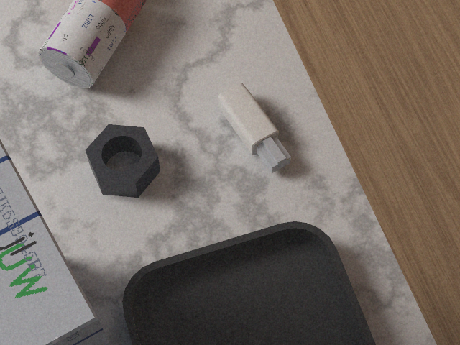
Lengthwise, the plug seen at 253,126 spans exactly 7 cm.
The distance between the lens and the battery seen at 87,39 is 62 cm.
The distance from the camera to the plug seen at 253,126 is 62 cm.
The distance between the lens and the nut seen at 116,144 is 62 cm.
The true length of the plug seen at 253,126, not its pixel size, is 7 cm.
